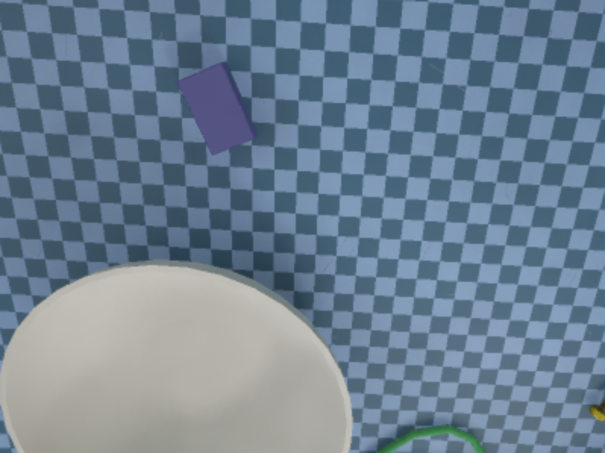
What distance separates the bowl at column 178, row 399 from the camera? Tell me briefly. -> Roughly 30.1 cm from the viewpoint.
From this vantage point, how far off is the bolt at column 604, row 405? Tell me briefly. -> 28.2 cm, roughly.
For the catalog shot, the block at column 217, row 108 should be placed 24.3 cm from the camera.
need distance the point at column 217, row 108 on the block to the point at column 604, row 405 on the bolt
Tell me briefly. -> About 26.8 cm apart.
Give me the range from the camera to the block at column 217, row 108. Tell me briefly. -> 23.8 cm.
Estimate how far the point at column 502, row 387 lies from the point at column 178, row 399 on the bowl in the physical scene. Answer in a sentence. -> The distance is about 19.1 cm.
